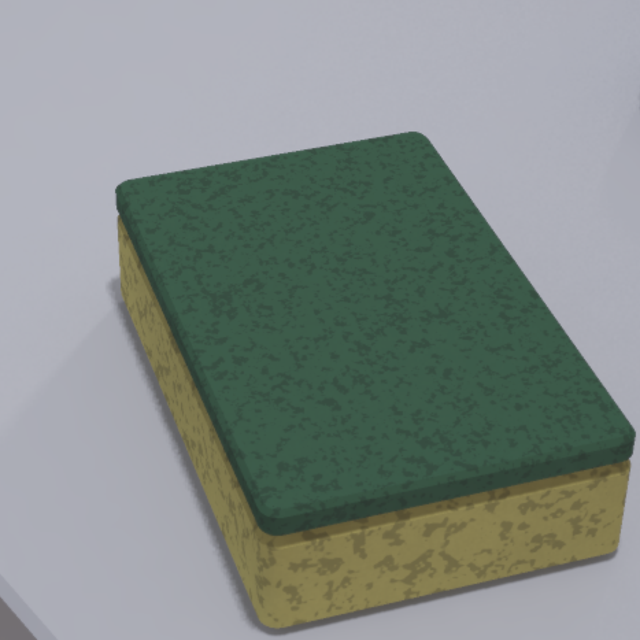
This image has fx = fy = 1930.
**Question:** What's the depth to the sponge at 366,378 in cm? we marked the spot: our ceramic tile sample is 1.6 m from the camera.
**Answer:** 34.3cm.

